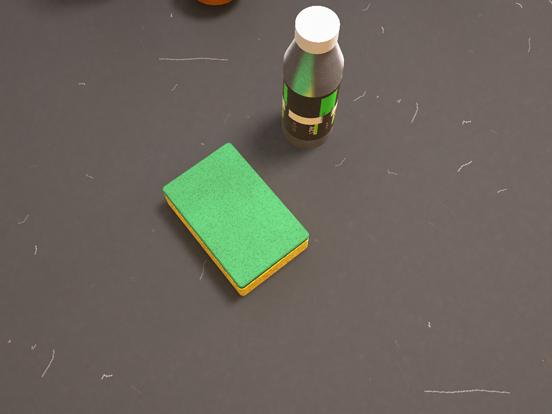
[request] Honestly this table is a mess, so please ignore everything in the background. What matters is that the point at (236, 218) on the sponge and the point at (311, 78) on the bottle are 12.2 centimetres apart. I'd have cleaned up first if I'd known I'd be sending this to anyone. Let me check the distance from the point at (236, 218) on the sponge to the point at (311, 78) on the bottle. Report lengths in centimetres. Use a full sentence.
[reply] As the crow flies, the point at (236, 218) on the sponge to the point at (311, 78) on the bottle is 12.2 centimetres.
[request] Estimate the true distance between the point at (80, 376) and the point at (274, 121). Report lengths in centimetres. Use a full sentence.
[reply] In the real scene, the point at (80, 376) and the point at (274, 121) are separated by 26.3 centimetres, point to point.
